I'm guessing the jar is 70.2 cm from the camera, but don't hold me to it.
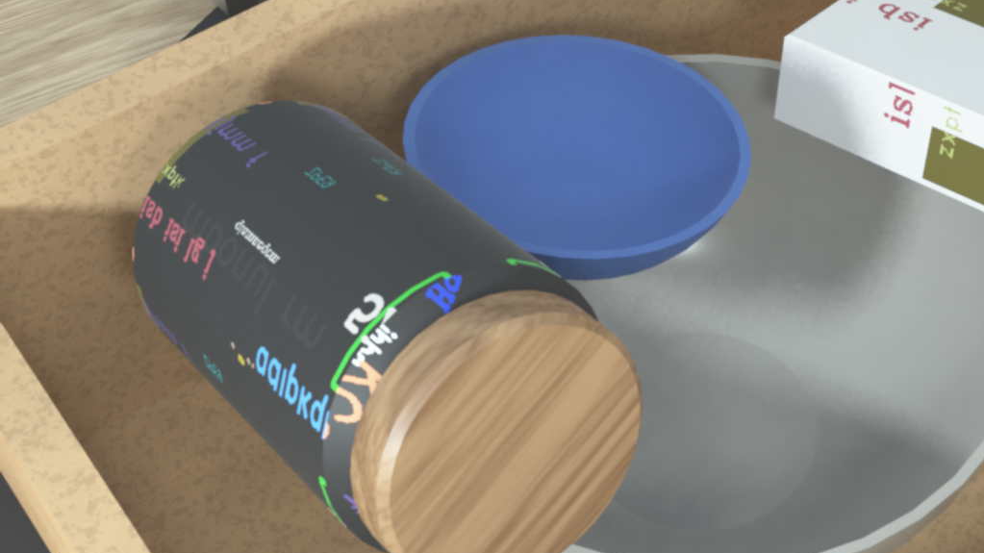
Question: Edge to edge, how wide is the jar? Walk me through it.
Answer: Depth: about 42.6 cm
Edge pixels: (288, 465), (476, 214)
Span in pixels = sqrt((476 - 288)^2 + (465 - 214)^2) = 314 px
Focal length: about 1920 px
Physical span = depth * span in pixels / focal length = 42.6 * 314 / 1920 = 7.0 cm
